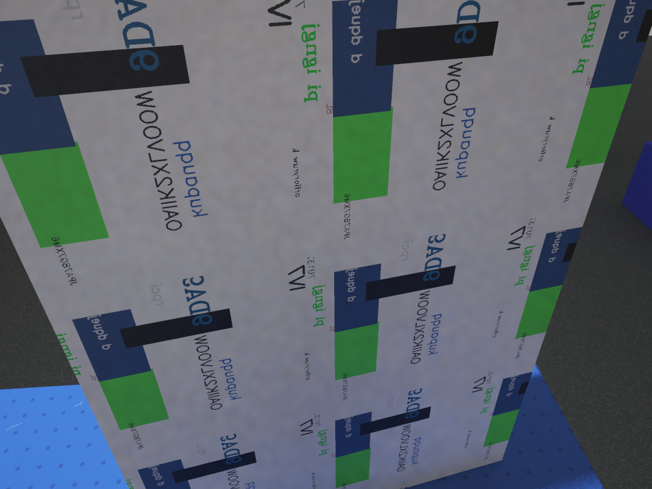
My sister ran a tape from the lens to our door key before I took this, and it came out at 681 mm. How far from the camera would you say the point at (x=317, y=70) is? About 135 mm.
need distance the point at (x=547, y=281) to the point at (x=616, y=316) Around 1436 mm.
